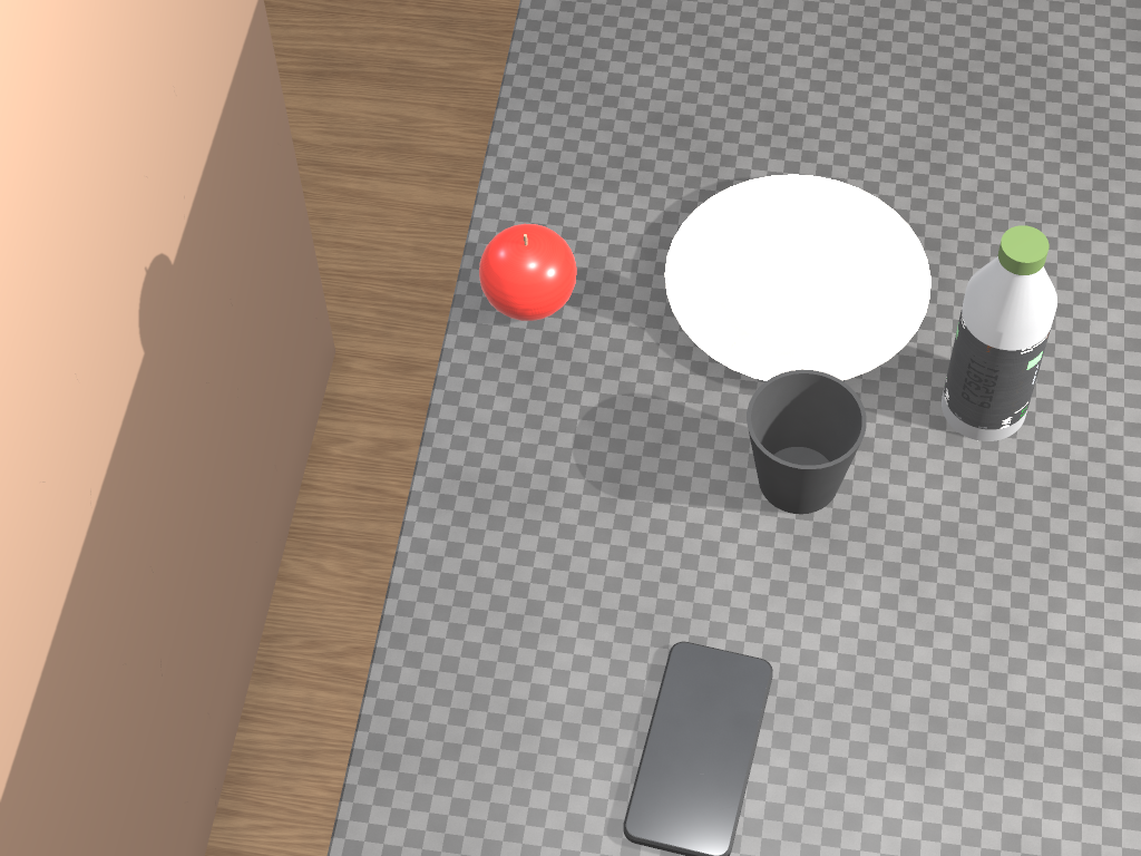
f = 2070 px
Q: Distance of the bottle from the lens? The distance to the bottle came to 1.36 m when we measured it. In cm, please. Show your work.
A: Depth: about 136.0 cm (given)
Answer: 136.0 cm
